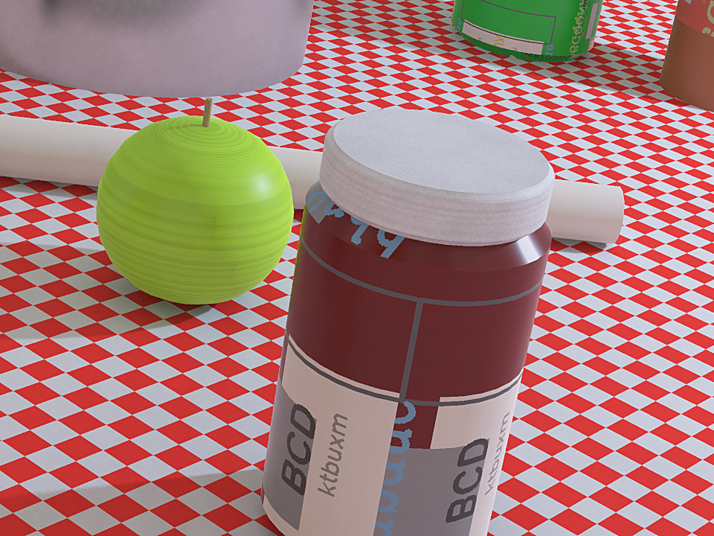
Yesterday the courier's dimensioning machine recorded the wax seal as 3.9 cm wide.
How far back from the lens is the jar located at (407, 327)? ~45.1 cm
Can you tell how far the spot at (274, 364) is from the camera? ~59.7 cm
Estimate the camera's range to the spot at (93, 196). ~70.3 cm
